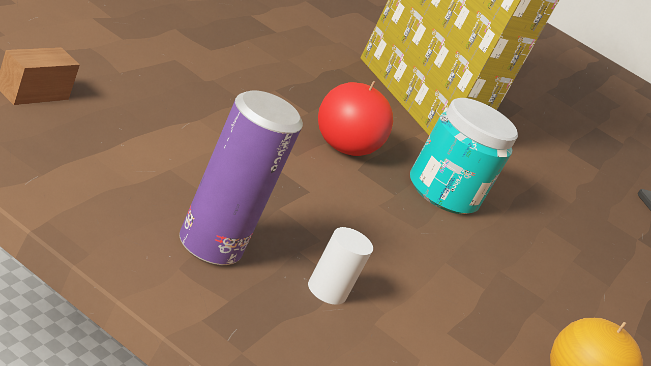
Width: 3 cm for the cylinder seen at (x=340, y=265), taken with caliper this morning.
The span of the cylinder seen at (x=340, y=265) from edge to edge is 3 cm.
